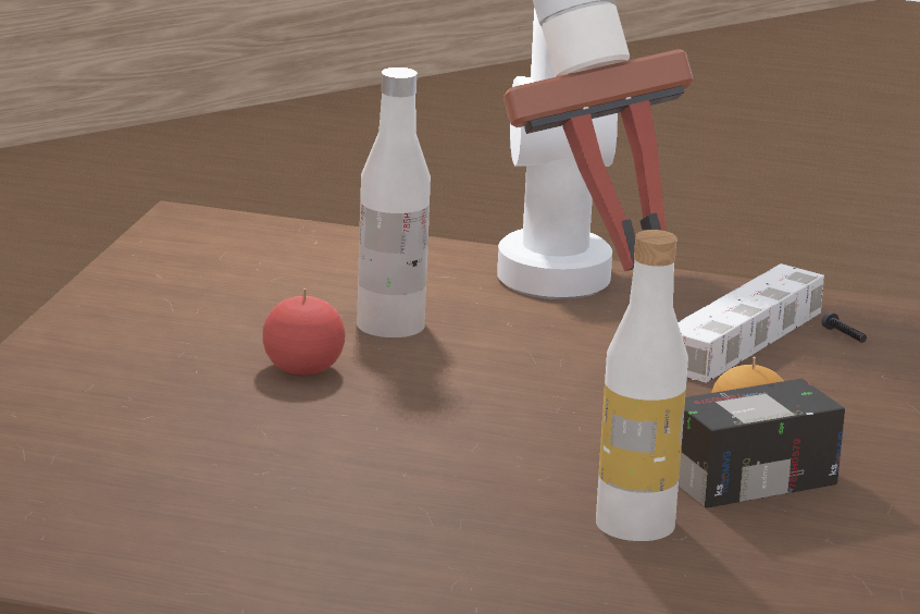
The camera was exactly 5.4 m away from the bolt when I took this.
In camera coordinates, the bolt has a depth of 5.4 m.
